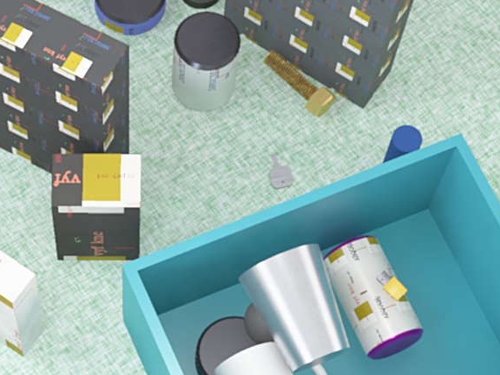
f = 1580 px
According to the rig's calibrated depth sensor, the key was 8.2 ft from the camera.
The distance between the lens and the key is 8.2 ft.
